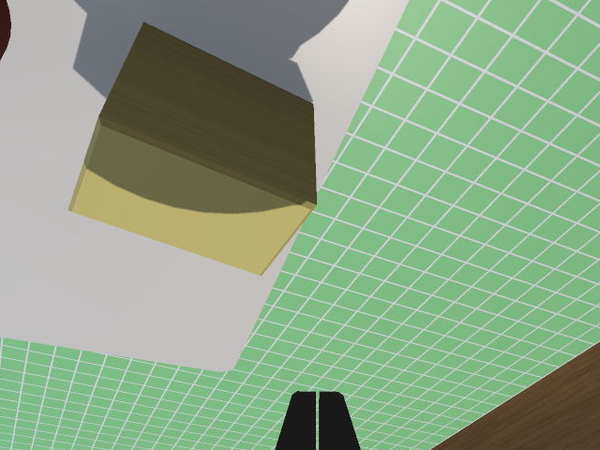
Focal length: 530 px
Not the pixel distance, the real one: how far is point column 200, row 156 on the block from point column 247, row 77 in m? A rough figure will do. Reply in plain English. About 0.05 m, straight-line.
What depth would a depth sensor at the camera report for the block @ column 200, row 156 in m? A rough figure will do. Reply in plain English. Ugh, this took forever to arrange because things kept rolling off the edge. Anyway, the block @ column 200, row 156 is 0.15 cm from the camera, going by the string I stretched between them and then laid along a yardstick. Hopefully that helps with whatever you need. It looks closer to 0.15 m, so I'd double-check that 0.15 cm.
